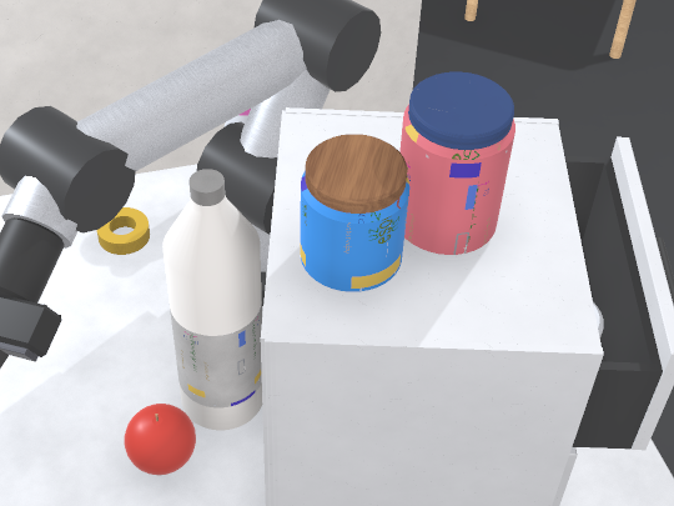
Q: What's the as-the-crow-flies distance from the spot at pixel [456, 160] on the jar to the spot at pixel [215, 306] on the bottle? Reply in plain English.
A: The straight-line distance between the spot at pixel [456, 160] on the jar and the spot at pixel [215, 306] on the bottle is 29 cm.
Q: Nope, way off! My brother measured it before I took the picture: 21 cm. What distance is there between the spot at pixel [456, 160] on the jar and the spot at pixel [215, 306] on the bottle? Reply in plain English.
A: Going straight from the spot at pixel [456, 160] on the jar to the spot at pixel [215, 306] on the bottle covers 21 cm.
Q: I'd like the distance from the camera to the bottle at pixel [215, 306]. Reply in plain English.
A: The range from the camera to the bottle at pixel [215, 306] is 70 cm.
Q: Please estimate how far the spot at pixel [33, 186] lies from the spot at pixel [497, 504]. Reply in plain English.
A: A string stretched from the spot at pixel [33, 186] to the spot at pixel [497, 504] would measure 38 cm.
